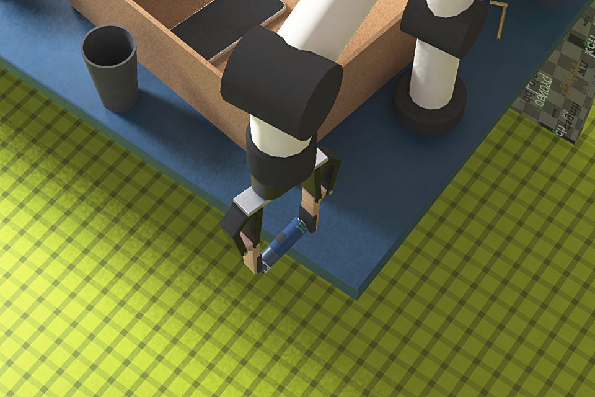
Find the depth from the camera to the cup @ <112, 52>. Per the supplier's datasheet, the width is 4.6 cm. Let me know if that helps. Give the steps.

Physical size ≈ 4.6 cm, as given
Opposite edges: (87, 68), (136, 67)
Size in the image = sqrt((136 - 87)^2 + (68 - 67)^2) = 49 px
Focal length ≈ 1150 px
Depth = focal length * physical size / size in the image = 1150 * 4.6 / 49 = 108.0 cm
